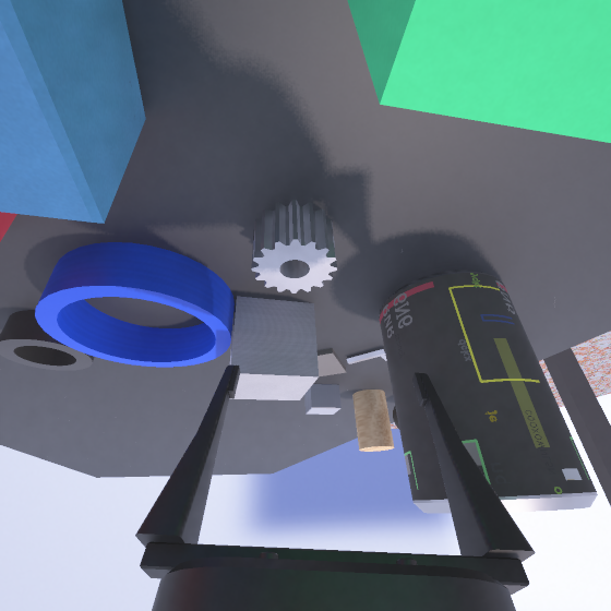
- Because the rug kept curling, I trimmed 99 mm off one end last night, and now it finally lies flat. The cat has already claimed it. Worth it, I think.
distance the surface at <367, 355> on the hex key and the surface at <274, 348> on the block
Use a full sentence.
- A string stretched from the surface at <367, 355> on the hex key to the surface at <274, 348> on the block would measure 109 mm.
